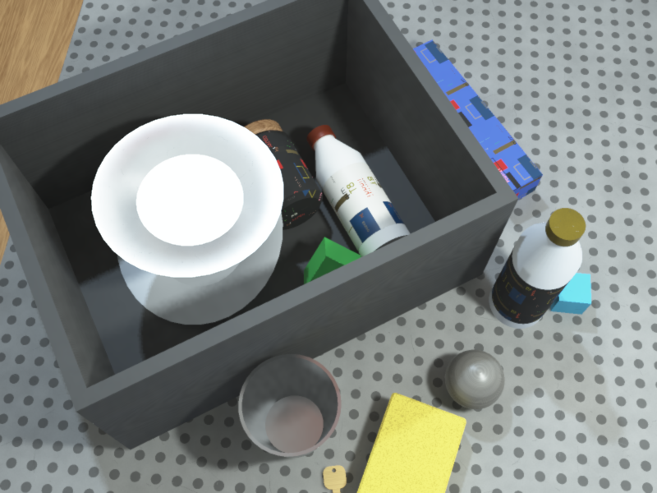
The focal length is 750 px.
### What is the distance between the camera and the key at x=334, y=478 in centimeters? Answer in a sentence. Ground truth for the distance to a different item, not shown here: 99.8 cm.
The key at x=334, y=478 sits about 70.6 cm away.

